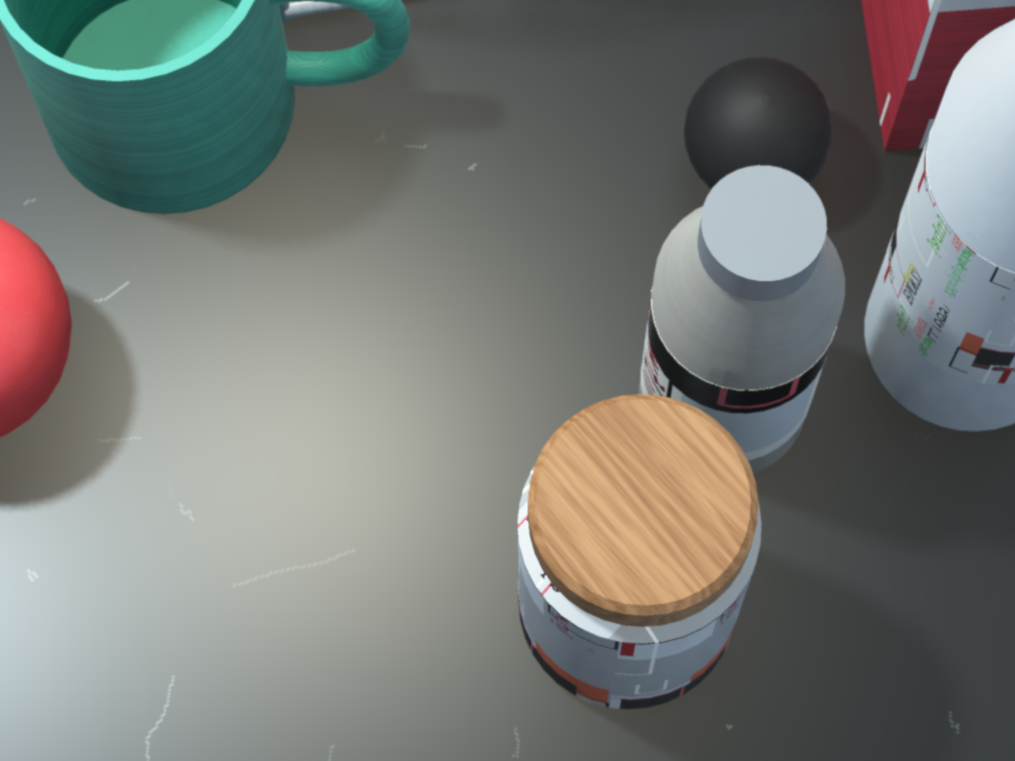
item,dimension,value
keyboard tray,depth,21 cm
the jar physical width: 5.9 cm
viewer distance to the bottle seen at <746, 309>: 58.6 cm
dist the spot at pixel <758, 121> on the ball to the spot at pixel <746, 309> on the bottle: 10.6 cm
